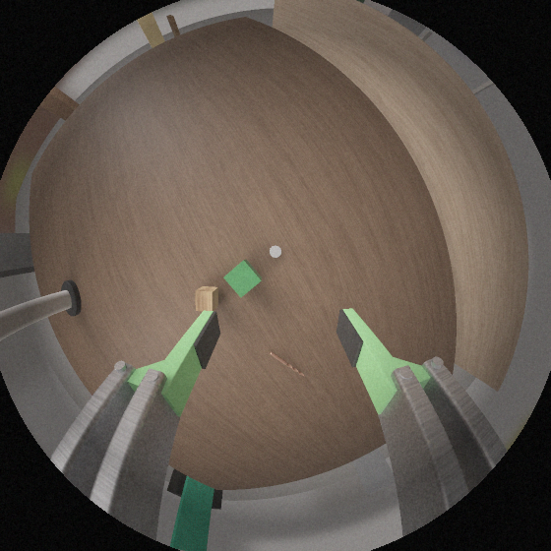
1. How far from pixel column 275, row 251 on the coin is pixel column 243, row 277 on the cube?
About 66 mm apart.
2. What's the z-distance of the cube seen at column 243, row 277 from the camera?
I'd estimate 235 mm.
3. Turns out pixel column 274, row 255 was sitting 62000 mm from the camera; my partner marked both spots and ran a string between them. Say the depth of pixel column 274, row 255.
62000 mm can't be right. It looks like about 267 mm.
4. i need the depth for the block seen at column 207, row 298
235 mm or so.
